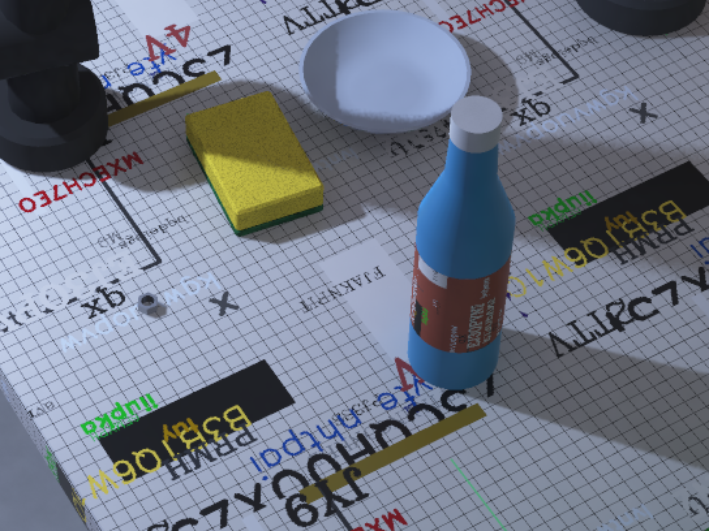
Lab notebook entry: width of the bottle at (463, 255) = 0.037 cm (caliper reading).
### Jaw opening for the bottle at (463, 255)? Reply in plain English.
About 6 cm, going by the photo. Is 0.037 cm a typo?

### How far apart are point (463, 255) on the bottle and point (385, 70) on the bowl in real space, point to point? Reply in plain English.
I get 32 cm.

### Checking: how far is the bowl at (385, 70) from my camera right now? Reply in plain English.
The bowl at (385, 70) sits about 163 cm away.

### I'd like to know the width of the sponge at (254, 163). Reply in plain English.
I'd put it at 7 cm.

